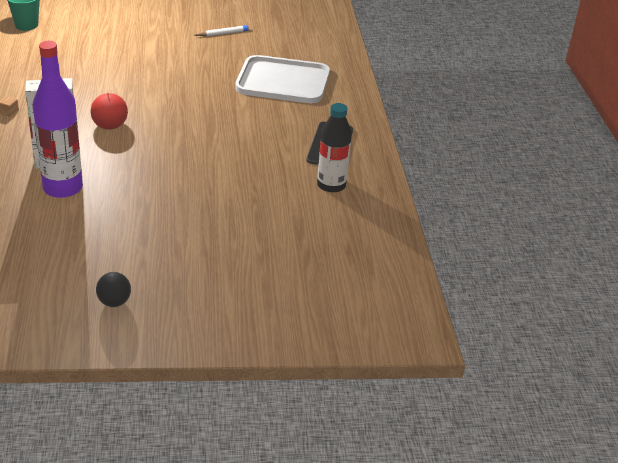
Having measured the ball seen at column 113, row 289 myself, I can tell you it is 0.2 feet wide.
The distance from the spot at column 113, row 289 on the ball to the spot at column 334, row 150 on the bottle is 1.8 feet.
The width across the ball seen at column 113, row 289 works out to 0.2 feet.
